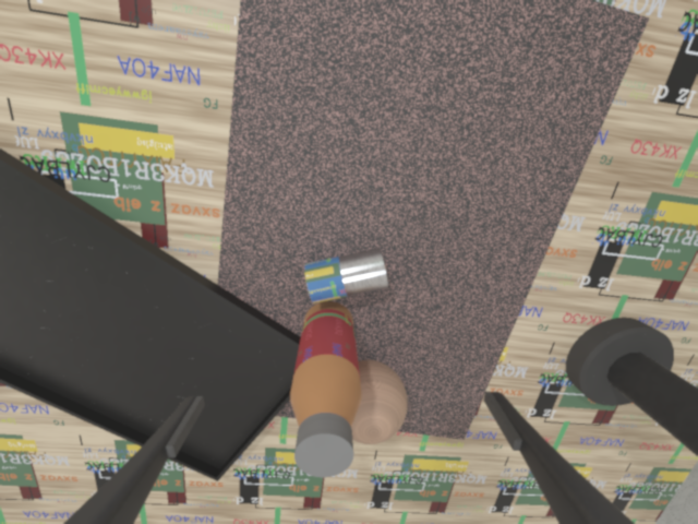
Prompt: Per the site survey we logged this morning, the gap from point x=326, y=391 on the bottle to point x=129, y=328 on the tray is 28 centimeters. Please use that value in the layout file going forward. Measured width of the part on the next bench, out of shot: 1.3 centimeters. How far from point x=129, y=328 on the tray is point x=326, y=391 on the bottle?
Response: 28 centimeters

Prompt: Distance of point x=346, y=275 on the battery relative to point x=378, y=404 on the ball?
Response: 14.2 centimeters

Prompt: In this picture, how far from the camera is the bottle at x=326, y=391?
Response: 23.2 centimeters

